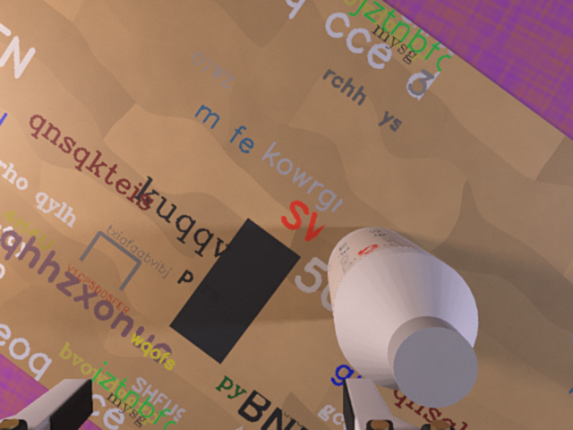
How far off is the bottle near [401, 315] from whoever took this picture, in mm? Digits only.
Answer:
180
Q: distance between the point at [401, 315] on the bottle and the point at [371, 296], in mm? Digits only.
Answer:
19
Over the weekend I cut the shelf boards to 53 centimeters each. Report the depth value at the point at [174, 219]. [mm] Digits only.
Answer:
335
